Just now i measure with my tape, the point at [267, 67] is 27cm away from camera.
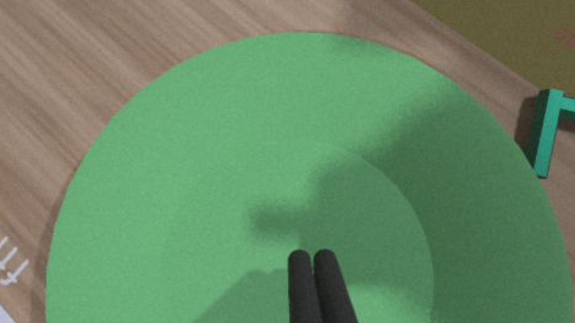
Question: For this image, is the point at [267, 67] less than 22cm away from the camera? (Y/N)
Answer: N

